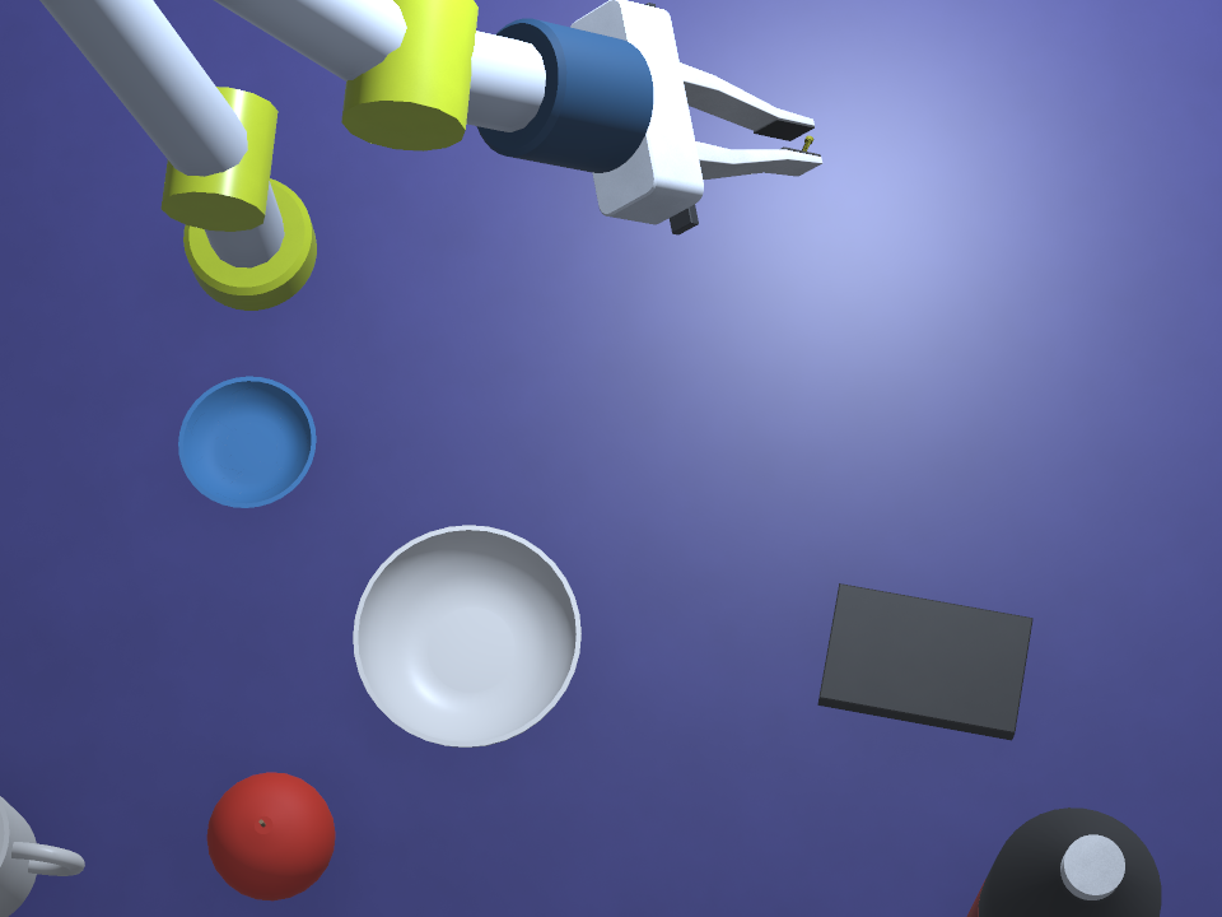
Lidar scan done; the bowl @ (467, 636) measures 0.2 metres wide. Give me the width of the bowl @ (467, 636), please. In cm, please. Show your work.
Physical span ≈ 20.0 cm (your figure)
There's nothing to calculate: the width is 20.0 cm.
